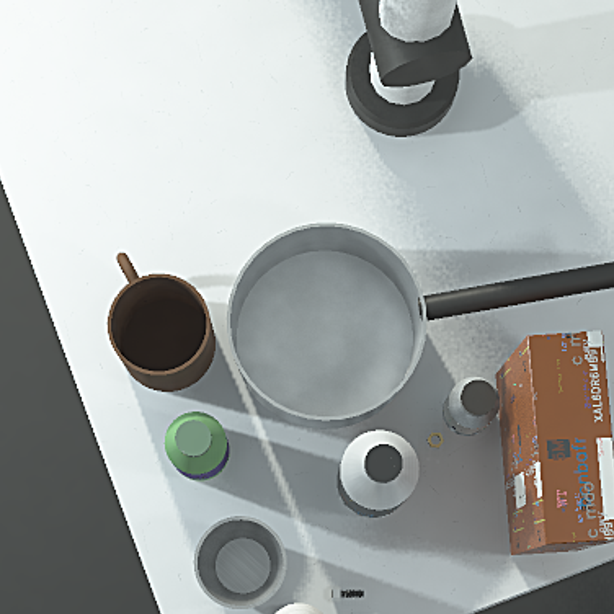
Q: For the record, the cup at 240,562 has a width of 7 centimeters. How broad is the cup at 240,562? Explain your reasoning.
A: Physical span = 7.0 cm (given)
No estimate is needed, so the answer is 7.0 cm.
